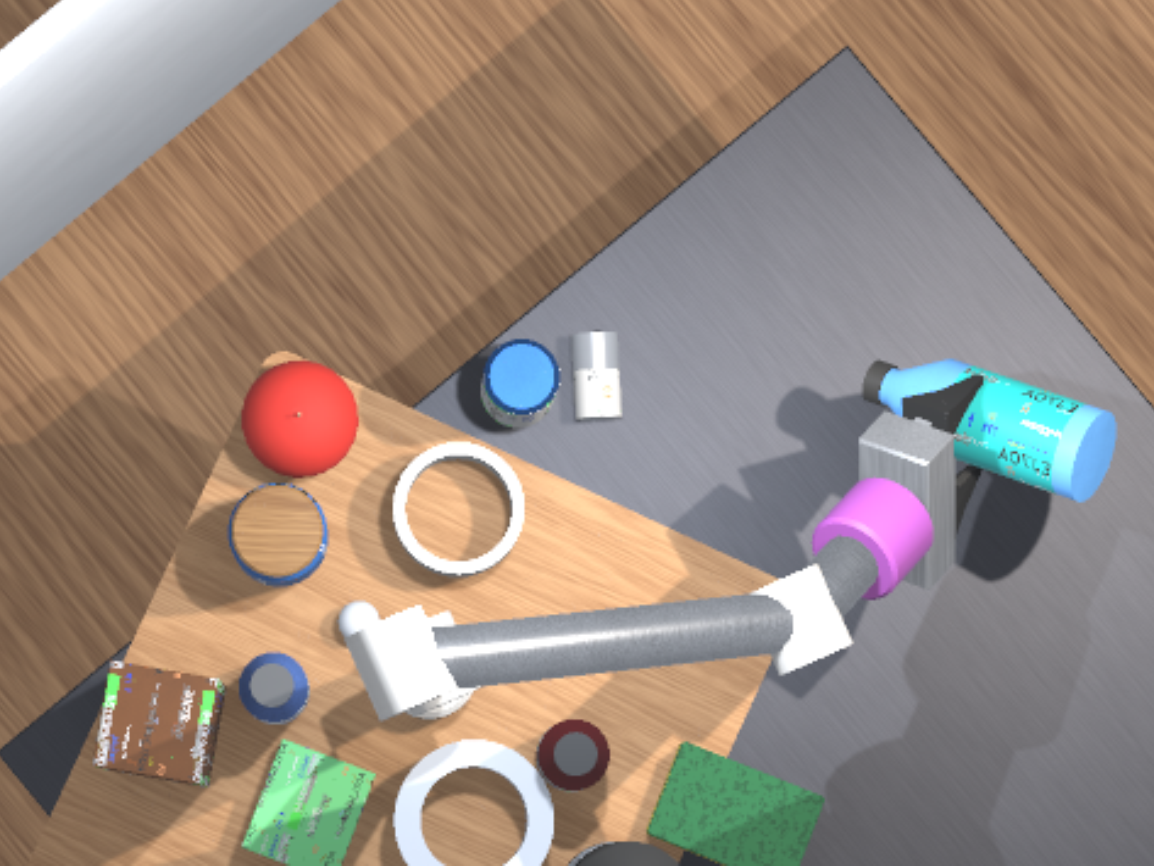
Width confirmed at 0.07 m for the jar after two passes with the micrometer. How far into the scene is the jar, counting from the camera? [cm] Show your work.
Real span = 7.0 cm (from the question)
Edge pixels: (234, 556), (322, 512)
Span in pixels = √((322 - 234)² + (556 - 512)²) = 98 px
Focal length ≈ 5760 px
Distance from the camera = focal length × real span / span in pixels = 5760 × 7.0 / 98 = 411.4 cm
